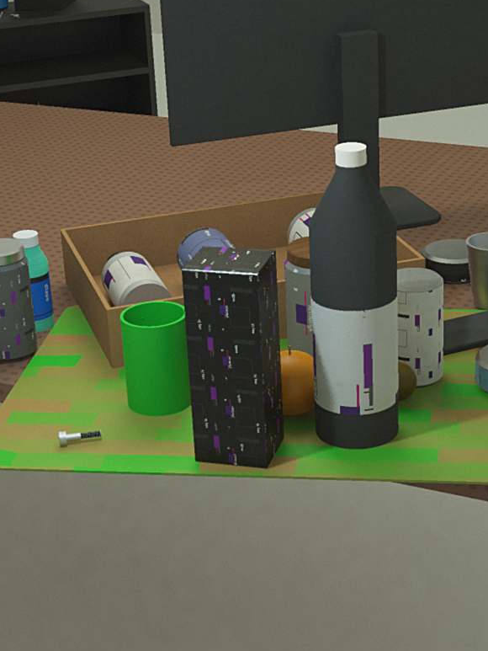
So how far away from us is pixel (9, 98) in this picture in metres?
roughly 3.8 meters
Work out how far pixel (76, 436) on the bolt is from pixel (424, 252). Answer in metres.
roughly 0.6 meters
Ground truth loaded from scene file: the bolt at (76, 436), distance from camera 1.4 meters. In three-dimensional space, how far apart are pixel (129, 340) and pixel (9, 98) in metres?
roughly 2.1 meters
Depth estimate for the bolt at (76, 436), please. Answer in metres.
1.4 meters
